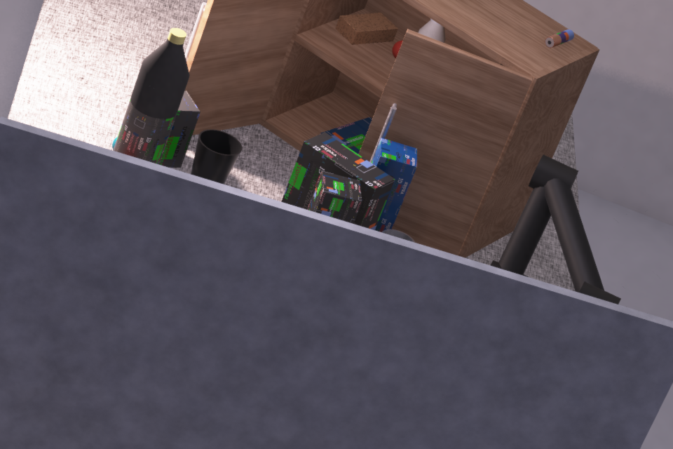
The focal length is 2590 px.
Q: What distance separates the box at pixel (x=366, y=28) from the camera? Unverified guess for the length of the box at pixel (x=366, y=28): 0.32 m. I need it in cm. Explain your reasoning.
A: Actual size ≈ 11.4 cm
Edge pixels: (338, 30), (395, 26)
Size in pixels = √((395 - 338)² + (30 - 26)²) = 57 px
Depth = focal length × actual size / size in pixels = 2590 × 11.4 / 57 = 518.0 cm
